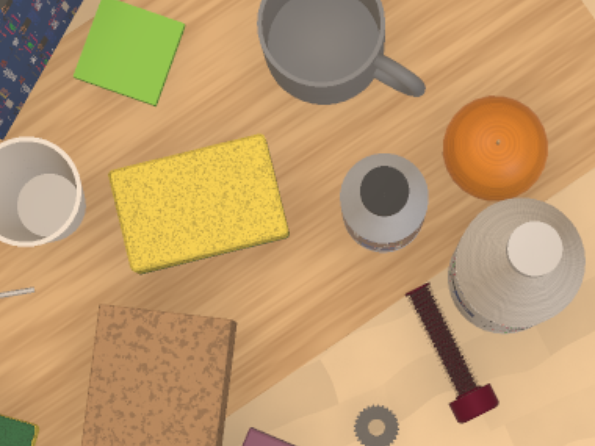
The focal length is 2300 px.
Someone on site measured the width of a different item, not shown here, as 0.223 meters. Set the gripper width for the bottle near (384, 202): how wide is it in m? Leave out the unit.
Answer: 0.05
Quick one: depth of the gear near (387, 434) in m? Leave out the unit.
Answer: 1.53
